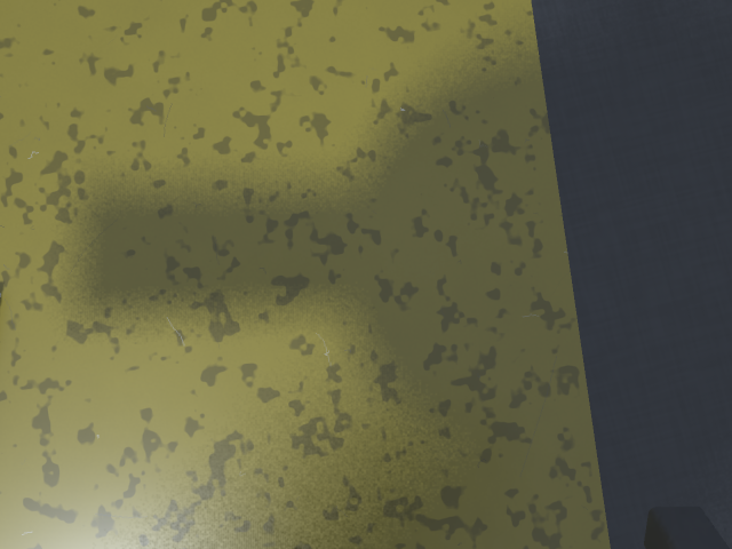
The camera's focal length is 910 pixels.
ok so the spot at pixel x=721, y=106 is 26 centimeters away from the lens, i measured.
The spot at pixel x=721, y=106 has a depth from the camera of 26 centimeters.
